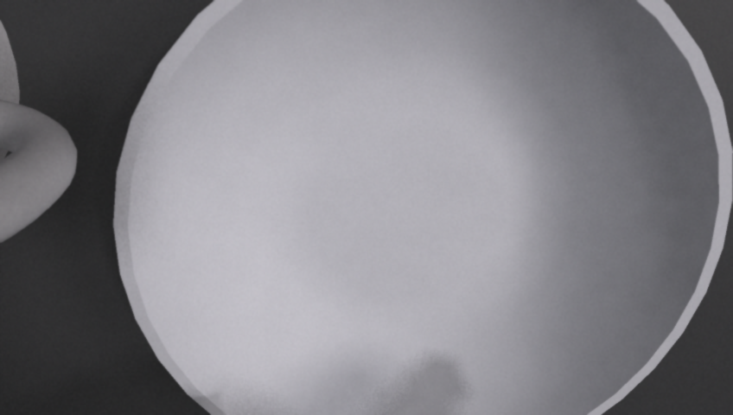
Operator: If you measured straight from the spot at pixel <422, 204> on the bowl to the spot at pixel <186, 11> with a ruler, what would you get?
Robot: I'd say 0.079 metres.
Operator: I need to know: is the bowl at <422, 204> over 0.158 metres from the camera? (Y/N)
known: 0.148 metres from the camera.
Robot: N
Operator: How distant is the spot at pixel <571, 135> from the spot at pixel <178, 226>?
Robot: It comes to 0.109 metres.
